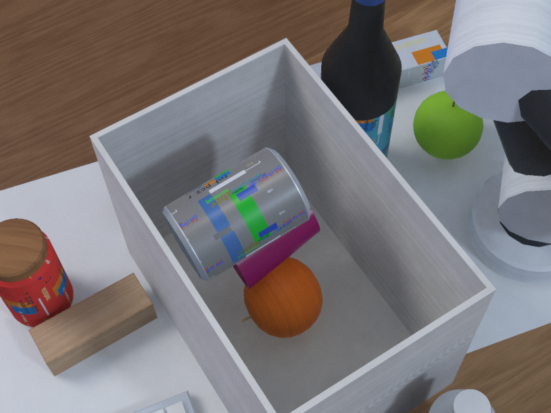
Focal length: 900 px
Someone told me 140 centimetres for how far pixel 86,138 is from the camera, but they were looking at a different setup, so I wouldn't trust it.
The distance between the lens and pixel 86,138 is 181.9 centimetres.
